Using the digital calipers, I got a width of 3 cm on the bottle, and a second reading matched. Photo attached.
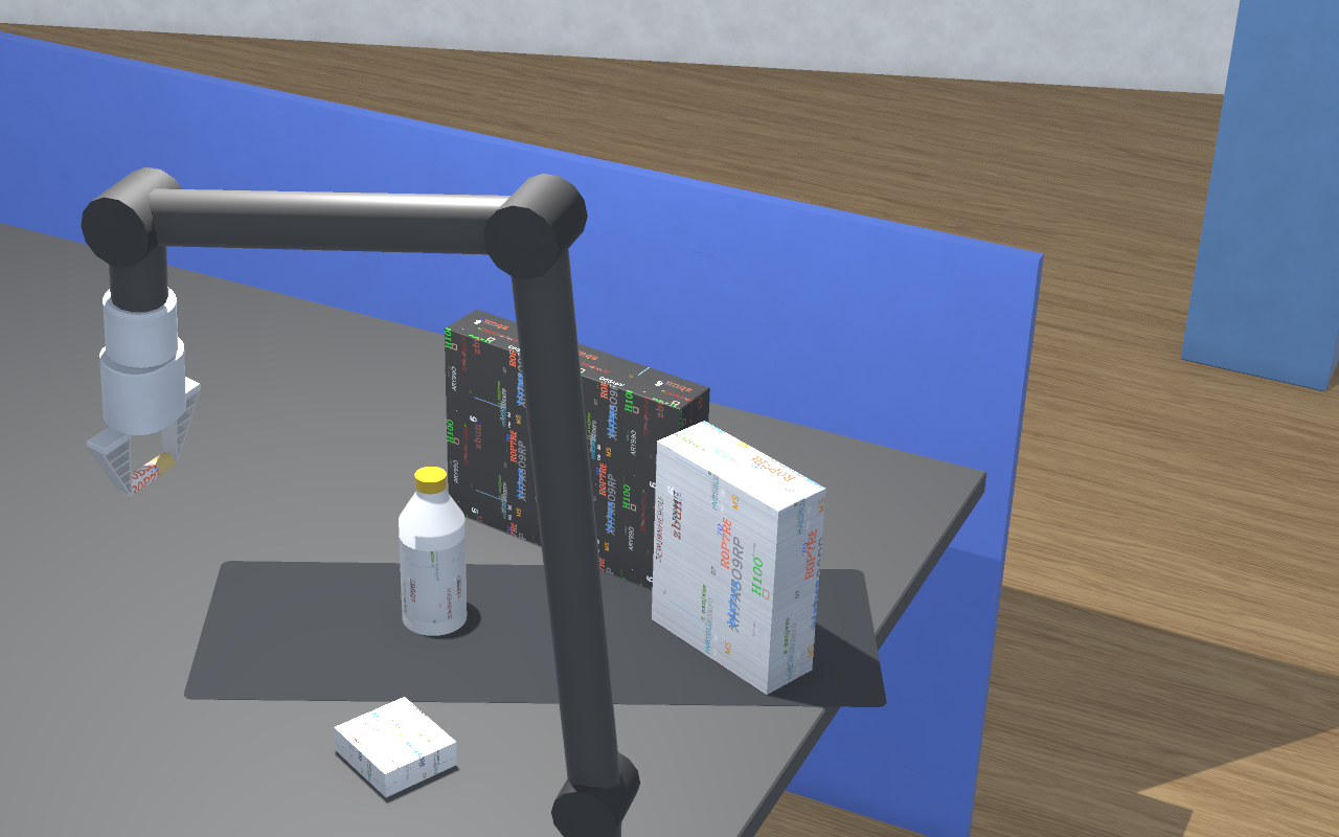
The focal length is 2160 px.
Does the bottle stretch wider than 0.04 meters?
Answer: no
